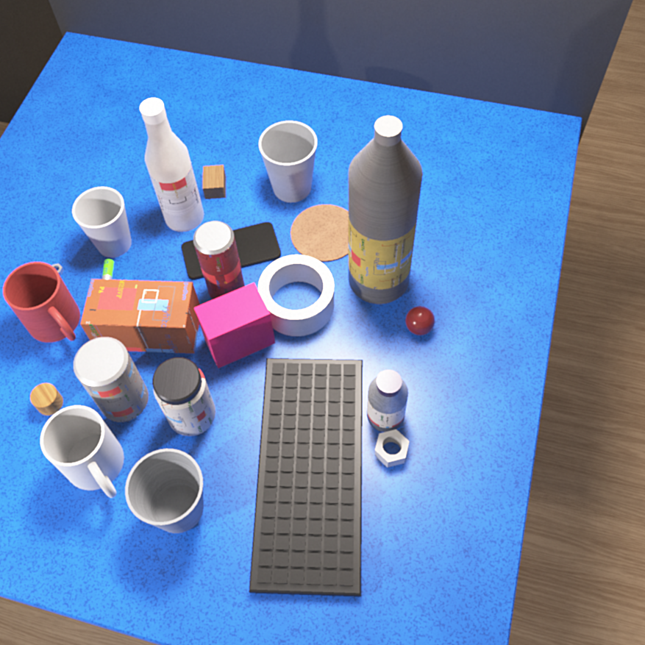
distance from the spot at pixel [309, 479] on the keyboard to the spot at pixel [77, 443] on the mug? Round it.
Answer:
Approximately 0.31 m
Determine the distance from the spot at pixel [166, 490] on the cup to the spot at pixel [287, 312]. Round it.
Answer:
Approximately 0.28 m
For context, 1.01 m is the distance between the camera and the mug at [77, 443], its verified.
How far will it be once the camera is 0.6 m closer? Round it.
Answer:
0.41 m
